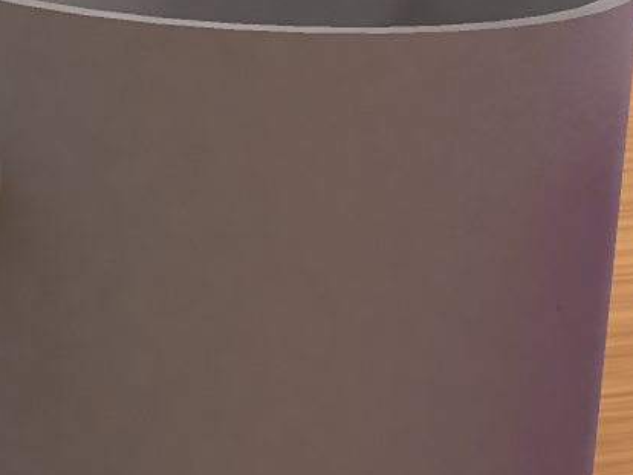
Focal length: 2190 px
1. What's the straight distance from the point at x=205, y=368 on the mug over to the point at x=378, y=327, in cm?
1.9 centimetres
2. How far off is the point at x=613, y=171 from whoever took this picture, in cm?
26 centimetres
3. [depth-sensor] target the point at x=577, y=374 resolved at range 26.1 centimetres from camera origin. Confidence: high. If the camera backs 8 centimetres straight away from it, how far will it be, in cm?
34.1 centimetres
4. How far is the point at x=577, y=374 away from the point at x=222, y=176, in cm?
5.6 centimetres
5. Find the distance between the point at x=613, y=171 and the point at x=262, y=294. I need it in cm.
5 centimetres
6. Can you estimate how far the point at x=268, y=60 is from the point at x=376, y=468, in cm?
4.8 centimetres
